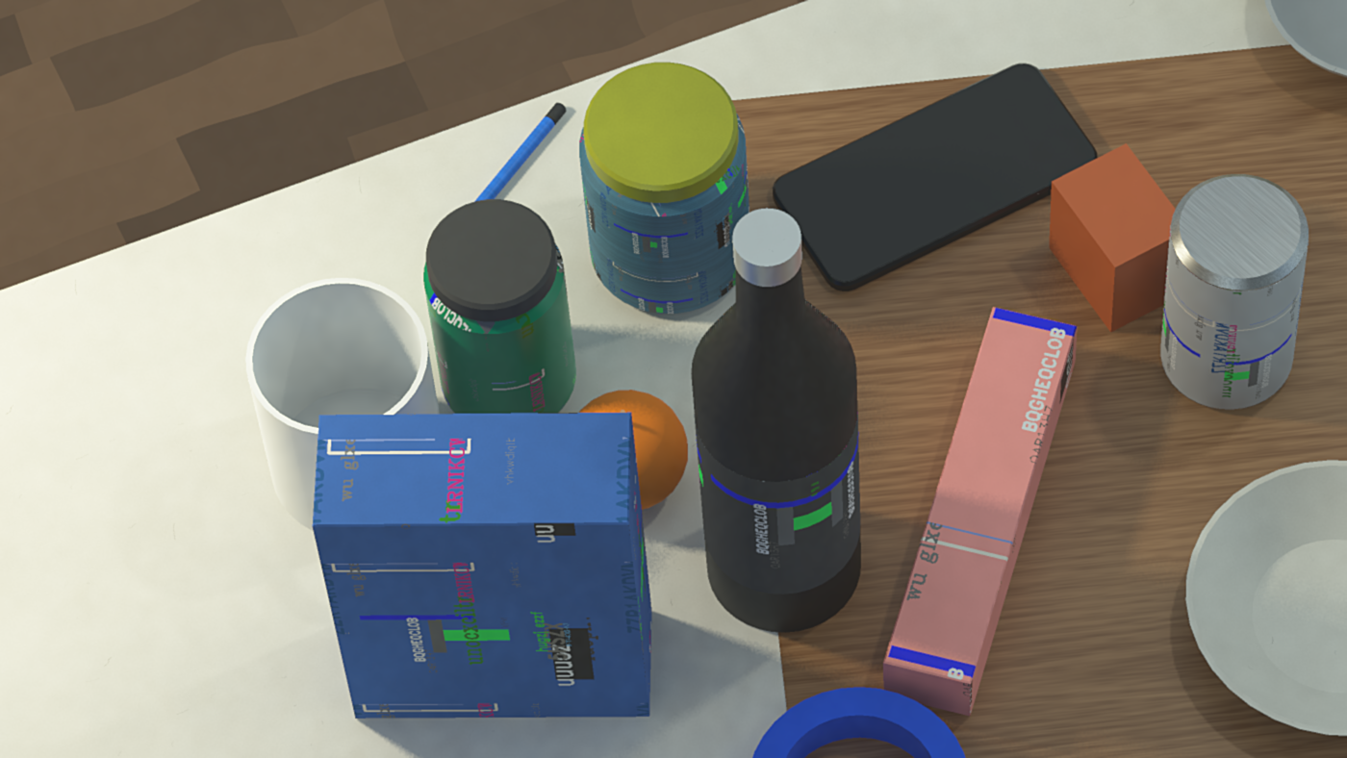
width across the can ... 0.2 feet
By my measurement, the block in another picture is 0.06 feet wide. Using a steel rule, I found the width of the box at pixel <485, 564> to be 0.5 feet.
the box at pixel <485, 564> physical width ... 0.5 feet
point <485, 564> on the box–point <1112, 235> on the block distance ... 1.2 feet
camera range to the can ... 7.5 feet
